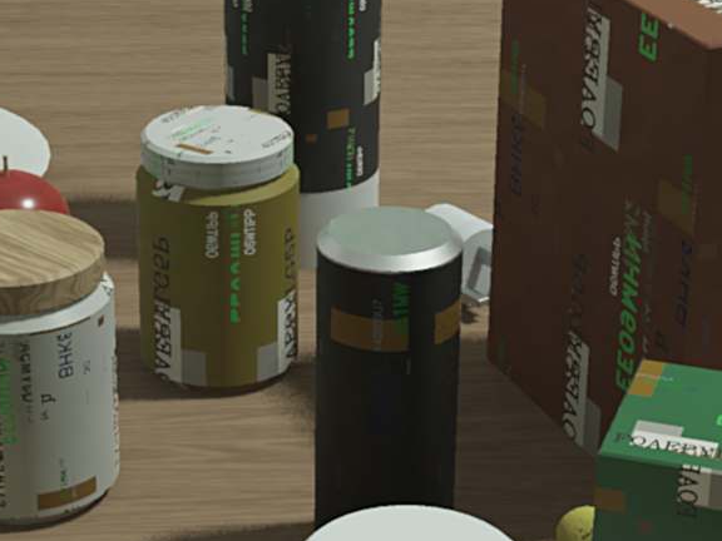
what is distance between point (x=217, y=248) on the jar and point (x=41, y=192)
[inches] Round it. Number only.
6
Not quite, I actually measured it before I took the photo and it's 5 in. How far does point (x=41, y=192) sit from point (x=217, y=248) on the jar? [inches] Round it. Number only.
5
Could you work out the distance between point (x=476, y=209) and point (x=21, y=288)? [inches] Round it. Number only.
14
